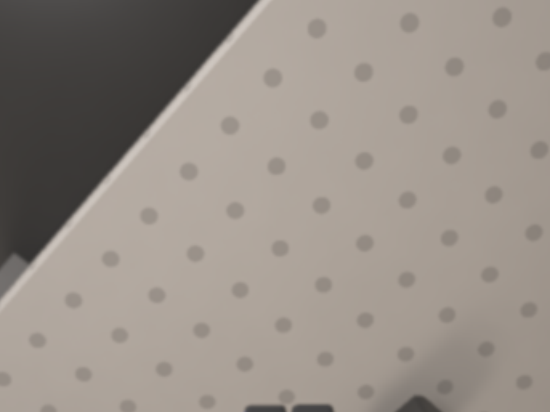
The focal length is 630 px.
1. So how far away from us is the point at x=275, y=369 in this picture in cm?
About 26.4 cm from the camera.
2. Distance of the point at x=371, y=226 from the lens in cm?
24.8 cm or so.
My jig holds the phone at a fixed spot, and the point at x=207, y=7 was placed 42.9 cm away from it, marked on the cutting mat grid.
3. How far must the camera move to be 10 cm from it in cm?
That comes to 32.9 cm.
